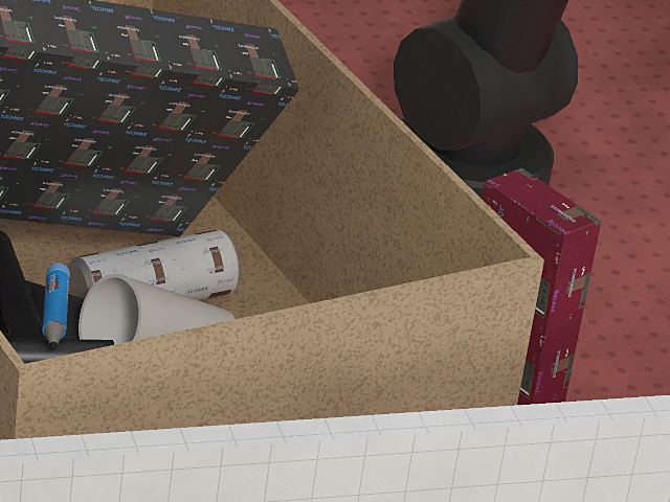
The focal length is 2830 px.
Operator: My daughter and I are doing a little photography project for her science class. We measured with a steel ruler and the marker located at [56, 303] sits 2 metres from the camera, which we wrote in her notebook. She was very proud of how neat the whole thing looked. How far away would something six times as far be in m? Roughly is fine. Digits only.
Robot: 12
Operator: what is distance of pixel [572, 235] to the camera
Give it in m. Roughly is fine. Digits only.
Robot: 2.1
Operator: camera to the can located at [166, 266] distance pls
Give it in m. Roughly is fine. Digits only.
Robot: 2.2
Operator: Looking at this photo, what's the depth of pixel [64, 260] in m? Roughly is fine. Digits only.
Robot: 2.3
